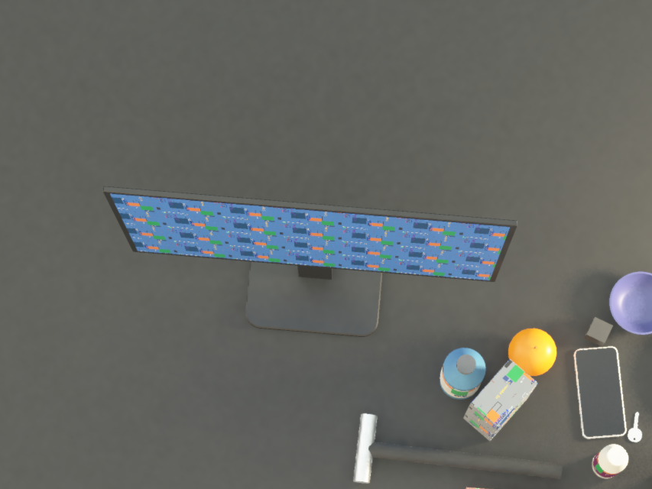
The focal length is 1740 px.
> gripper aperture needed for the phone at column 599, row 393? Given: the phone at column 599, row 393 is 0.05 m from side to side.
0.05 m
